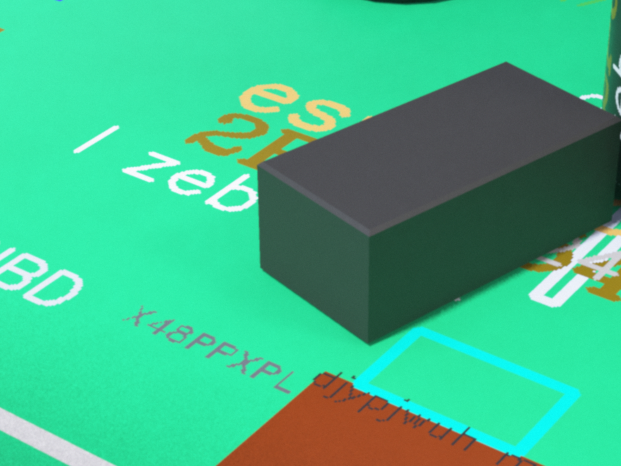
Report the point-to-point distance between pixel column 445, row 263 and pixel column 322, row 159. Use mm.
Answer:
Straight line: 31 millimeters.
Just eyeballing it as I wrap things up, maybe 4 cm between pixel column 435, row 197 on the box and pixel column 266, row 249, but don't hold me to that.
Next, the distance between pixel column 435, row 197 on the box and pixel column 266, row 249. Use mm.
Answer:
Around 39 millimeters, point to point.
